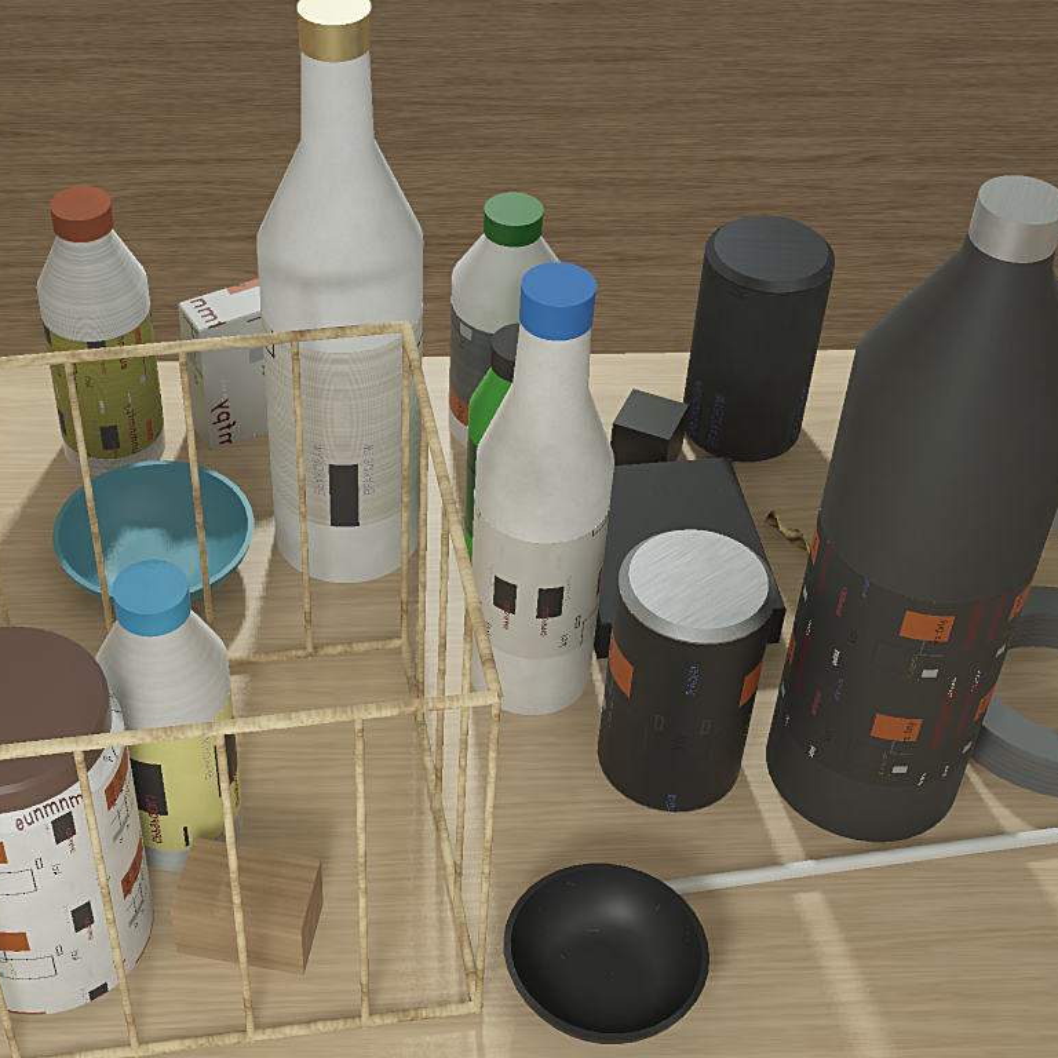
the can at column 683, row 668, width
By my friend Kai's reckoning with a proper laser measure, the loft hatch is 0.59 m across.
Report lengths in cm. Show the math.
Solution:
Depth ≈ 77.3 cm
Edge pixels: (609, 656), (756, 685)
Size in pixels = √((756 - 609)² + (685 - 656)²) = 150 px
Focal length ≈ 1810 px
Actual size = depth · size in pixels / focal length = 77.3 · 150 / 1810 = 6.4 cm
